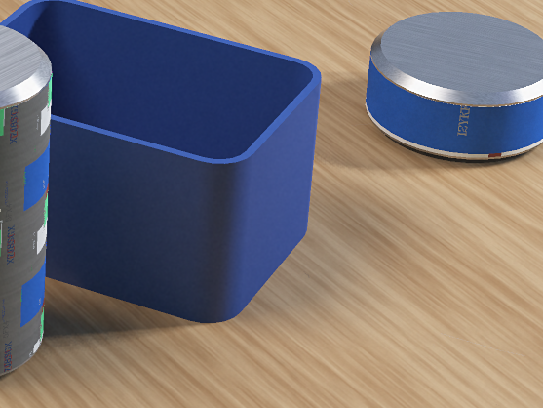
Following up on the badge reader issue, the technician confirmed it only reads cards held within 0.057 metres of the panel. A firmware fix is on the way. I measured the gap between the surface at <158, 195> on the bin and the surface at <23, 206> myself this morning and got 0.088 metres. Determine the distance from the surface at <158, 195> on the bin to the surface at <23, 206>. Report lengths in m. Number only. 0.088
